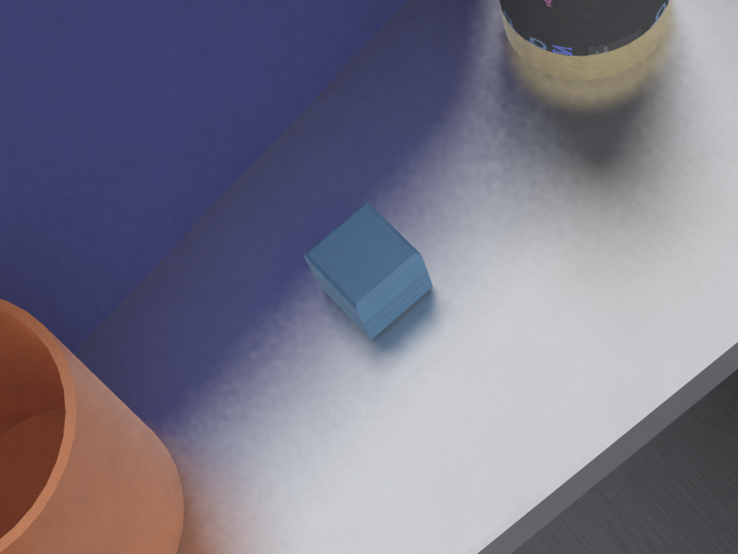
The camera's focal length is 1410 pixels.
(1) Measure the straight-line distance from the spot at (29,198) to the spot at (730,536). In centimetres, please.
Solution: 85.2 centimetres
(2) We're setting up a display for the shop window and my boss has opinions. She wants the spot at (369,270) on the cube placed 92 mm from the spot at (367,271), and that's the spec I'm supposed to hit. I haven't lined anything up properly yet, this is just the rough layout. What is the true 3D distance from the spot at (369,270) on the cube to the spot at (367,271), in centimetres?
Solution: 0.1 centimetres
